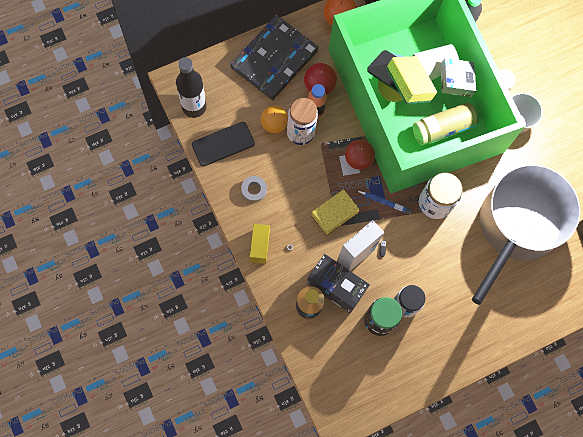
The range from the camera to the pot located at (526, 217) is 1.9 m.
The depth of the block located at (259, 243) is 1.9 m.
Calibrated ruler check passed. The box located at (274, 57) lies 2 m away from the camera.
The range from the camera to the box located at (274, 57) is 2 m.
